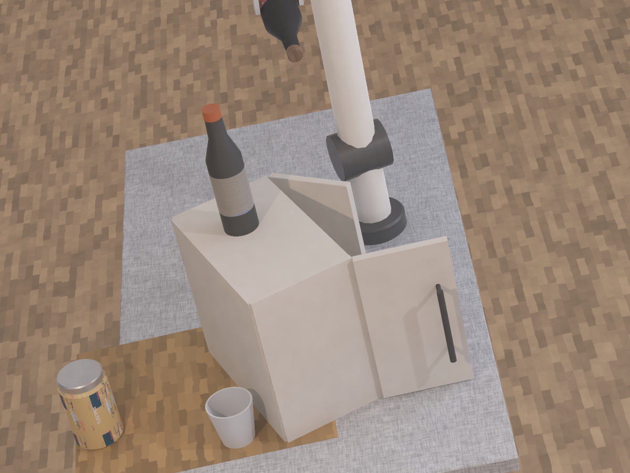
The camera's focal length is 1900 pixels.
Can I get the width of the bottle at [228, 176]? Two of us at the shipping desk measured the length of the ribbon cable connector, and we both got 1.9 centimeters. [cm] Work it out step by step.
Depth ≈ 308.5 cm
Edge pixels: (209, 174), (244, 165)
Span in the image = √((244 − 209)² + (174 − 165)²) = 36 px
Physical span = depth × span in the image / focal length = 308.5 × 36 / 1900 = 5.8 cm
